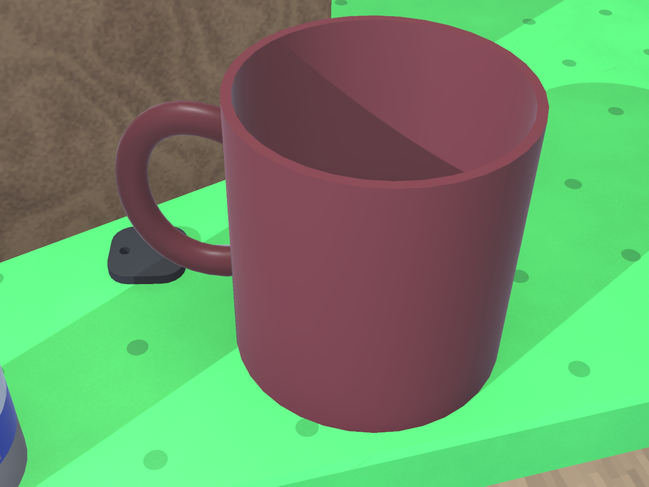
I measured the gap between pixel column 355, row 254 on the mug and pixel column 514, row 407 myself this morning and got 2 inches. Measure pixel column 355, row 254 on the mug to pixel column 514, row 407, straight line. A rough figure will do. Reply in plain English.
Using the given value, 2 inches.
